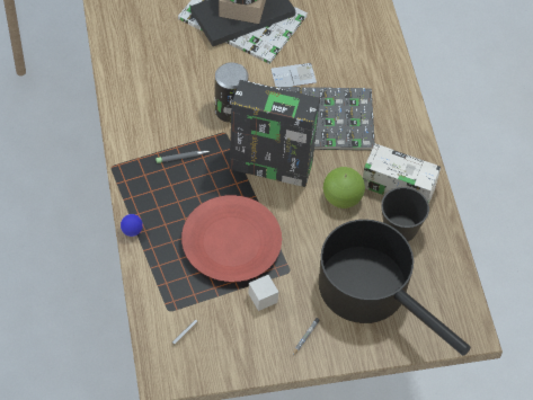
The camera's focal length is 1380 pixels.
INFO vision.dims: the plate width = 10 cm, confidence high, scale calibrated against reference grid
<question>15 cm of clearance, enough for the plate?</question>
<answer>Yes.</answer>
